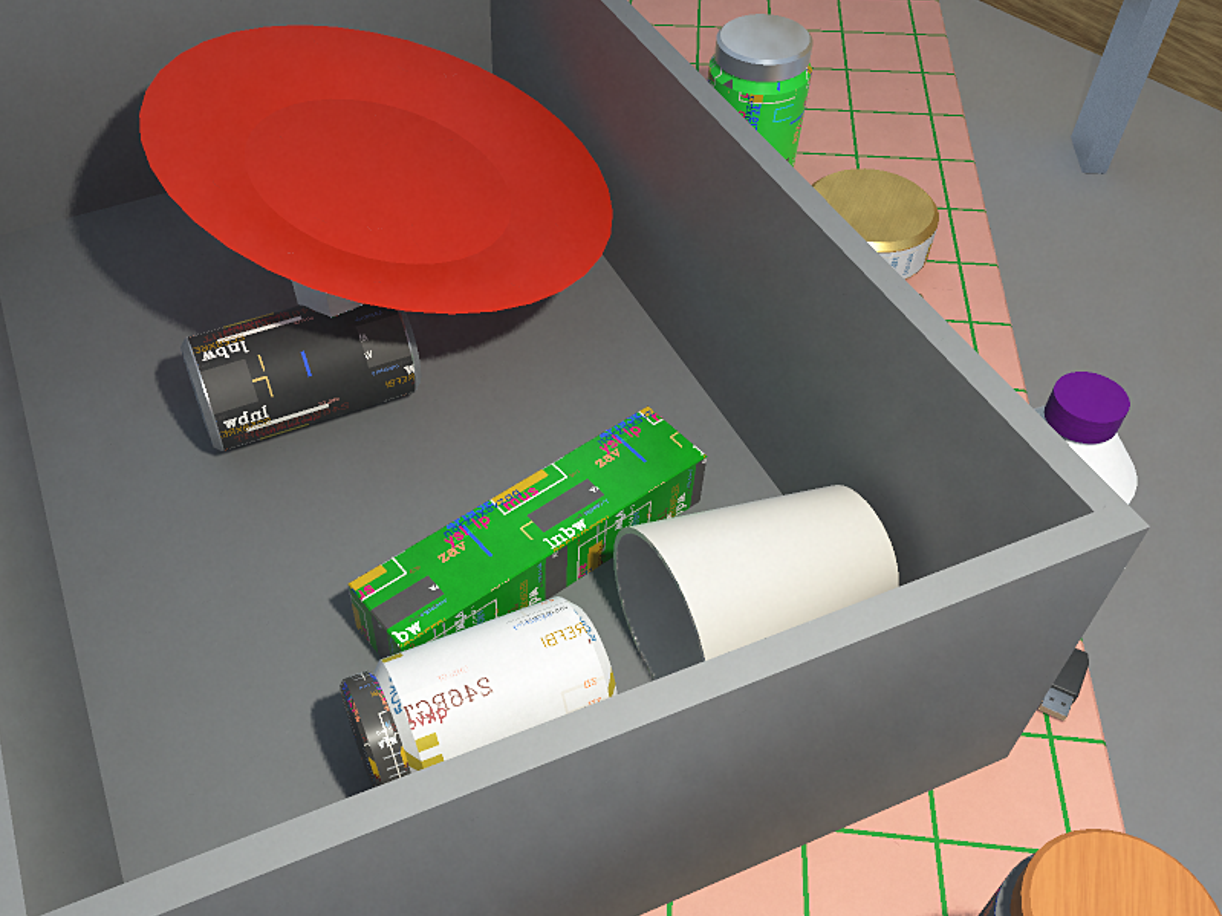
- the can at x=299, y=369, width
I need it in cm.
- Approx. 6.3 cm
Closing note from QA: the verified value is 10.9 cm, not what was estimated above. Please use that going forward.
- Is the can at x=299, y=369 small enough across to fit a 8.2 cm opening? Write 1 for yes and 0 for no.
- 0
